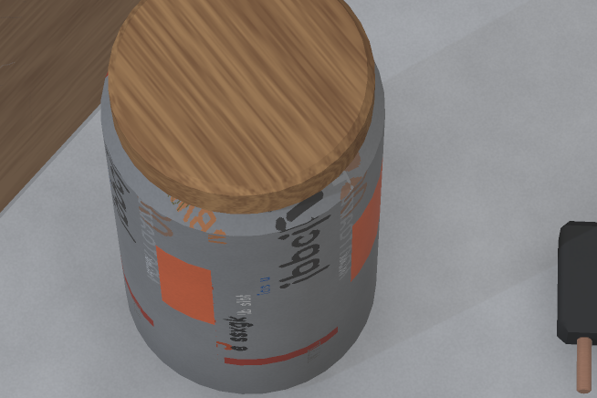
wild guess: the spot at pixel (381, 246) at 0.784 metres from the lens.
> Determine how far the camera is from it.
0.867 metres
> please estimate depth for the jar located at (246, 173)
0.725 metres
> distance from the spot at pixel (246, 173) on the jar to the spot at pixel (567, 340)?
0.162 metres
